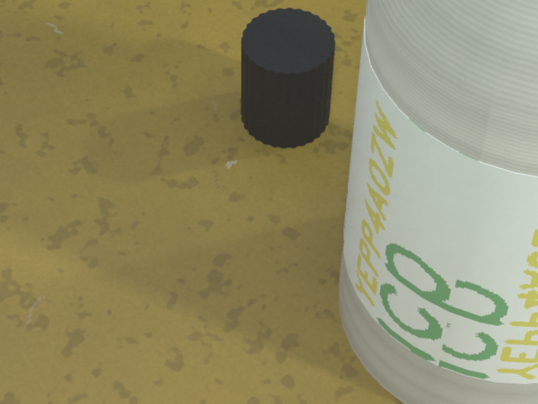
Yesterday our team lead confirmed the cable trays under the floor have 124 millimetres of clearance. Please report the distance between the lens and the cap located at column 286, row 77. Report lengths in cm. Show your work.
Actual size ~ 2.5 cm
Endpoints: (288, 8), (288, 147)
Apparent size = 147 - 8 = 139 px
Focal length ~ 1380 px
Depth = focal length * actual size / apparent size = 1380 * 2.5 / 139 = 24.8 cm
